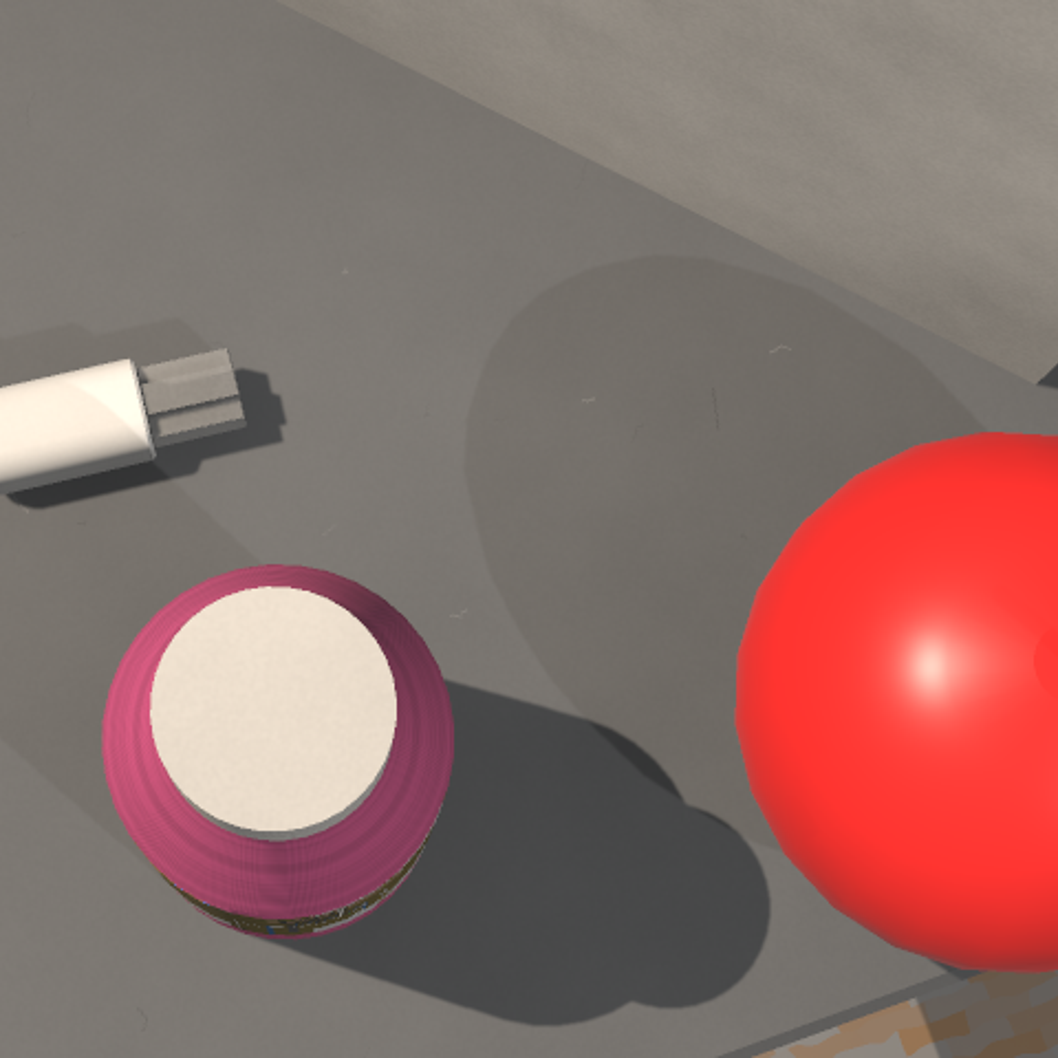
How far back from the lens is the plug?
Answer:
about 411 mm
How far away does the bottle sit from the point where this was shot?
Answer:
about 320 mm
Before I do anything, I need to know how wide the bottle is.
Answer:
about 47 mm
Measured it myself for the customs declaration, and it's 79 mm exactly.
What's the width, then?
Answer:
79 mm
